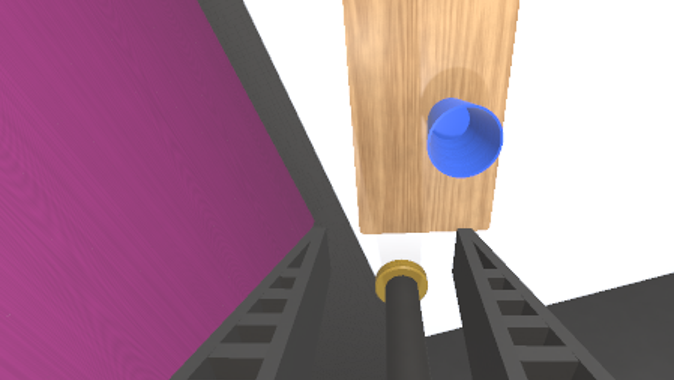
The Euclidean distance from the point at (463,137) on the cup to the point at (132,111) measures 0.577 m.
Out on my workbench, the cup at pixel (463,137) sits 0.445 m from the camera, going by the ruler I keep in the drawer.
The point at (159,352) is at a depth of 0.553 m.
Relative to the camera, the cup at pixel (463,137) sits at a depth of 0.445 m.
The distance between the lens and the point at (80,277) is 0.491 m.
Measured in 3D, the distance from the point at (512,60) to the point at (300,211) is 0.916 m.
